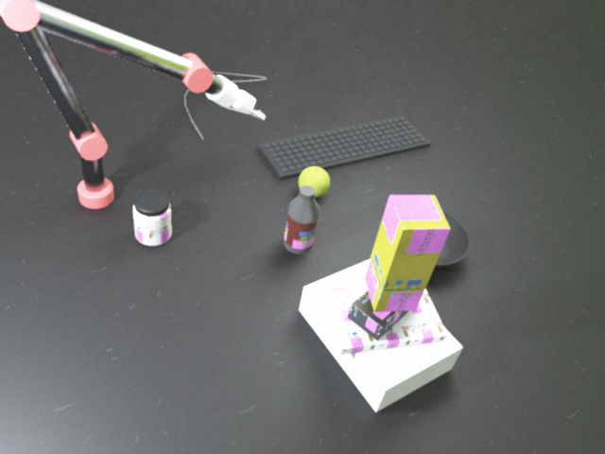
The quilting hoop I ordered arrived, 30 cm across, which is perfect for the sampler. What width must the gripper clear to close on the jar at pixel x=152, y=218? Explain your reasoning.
Distance ≈ 115.8 cm
Edges: (134, 217), (170, 217)
Size in pixels = 170 - 134 = 36 px
Focal length ≈ 600 px
Physical size = distance · size in pixels / focal length = 115.8 · 36 / 600 = 6.9 cm
